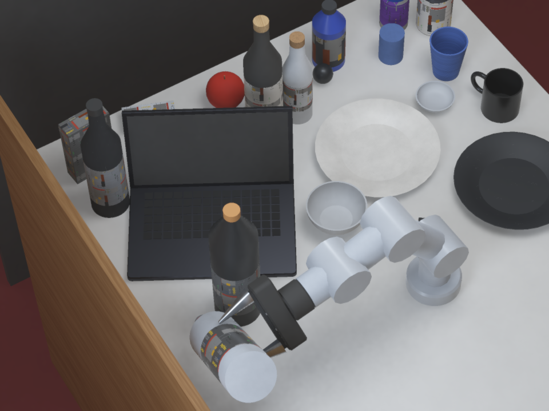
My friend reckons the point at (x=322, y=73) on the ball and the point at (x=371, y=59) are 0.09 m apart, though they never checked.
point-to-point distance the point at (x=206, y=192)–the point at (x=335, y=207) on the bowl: 0.26 m
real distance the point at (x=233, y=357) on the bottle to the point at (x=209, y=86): 0.82 m
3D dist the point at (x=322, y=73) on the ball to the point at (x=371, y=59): 0.13 m
